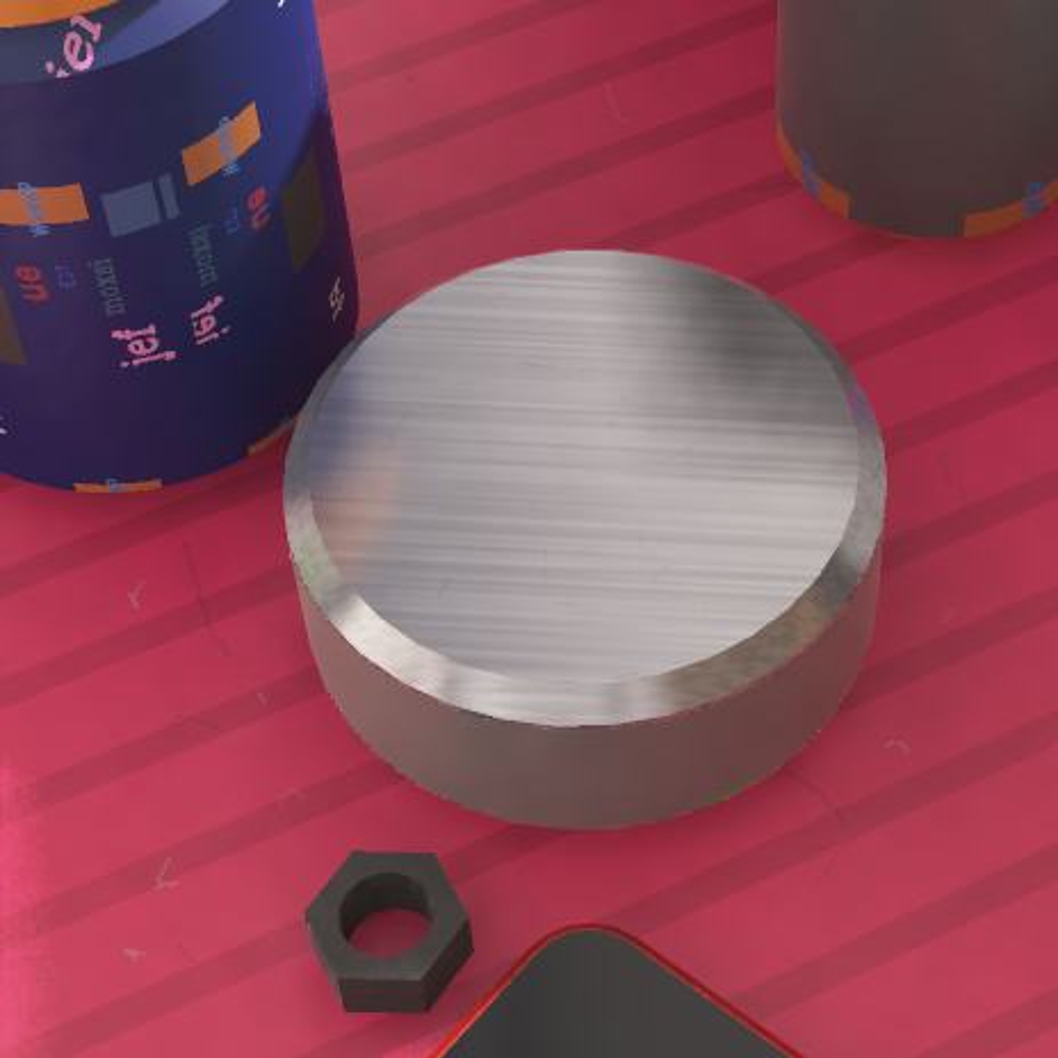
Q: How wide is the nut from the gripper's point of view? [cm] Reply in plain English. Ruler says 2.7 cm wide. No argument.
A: It's 2.7 cm.
